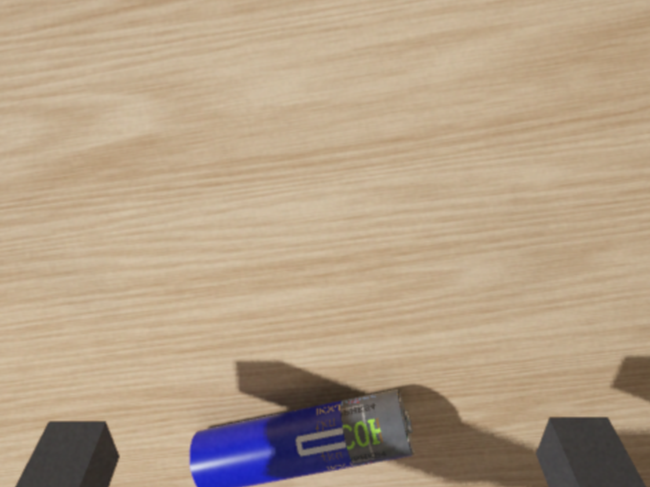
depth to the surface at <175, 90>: 12cm
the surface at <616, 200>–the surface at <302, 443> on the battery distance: 11cm
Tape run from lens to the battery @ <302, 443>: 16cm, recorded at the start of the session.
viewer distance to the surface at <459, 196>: 14cm
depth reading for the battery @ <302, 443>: 16cm
